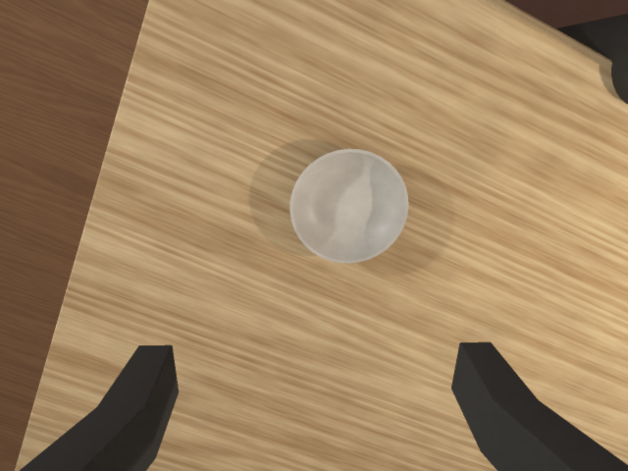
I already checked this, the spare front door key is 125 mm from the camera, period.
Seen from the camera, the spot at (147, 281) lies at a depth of 459 mm.
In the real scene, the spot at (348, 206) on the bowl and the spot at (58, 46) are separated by 1206 mm, point to point.
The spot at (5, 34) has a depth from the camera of 1197 mm.
